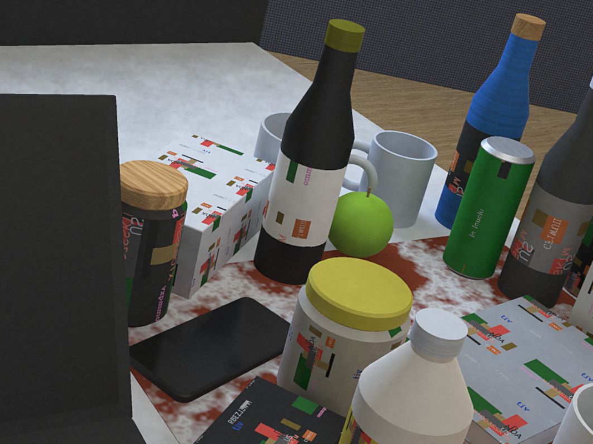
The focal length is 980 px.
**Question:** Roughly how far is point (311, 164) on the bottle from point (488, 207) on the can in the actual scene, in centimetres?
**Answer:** 20

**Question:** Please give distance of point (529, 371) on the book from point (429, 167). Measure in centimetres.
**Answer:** 27

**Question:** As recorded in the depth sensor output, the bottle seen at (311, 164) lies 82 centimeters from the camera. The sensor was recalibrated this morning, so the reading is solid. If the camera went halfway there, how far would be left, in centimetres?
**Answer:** 41

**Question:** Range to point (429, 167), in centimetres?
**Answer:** 100

